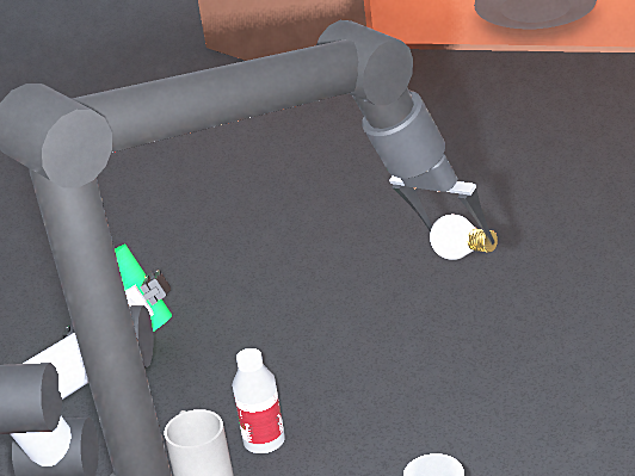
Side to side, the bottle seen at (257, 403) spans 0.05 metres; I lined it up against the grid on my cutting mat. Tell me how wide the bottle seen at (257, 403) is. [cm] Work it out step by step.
True span ≈ 5.0 cm, as given
So the width is 5.0 cm.
